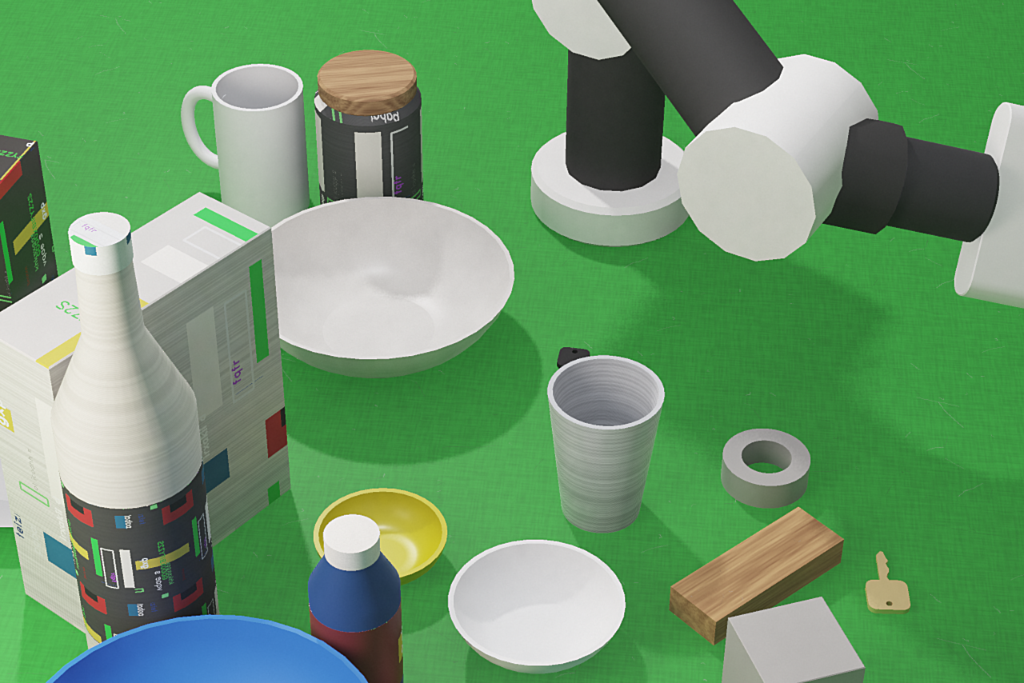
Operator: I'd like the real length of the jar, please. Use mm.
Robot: 106
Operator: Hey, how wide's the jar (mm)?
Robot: 75
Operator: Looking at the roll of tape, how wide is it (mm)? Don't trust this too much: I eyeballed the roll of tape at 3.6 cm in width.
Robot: 55
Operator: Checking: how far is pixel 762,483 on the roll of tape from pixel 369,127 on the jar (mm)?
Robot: 394
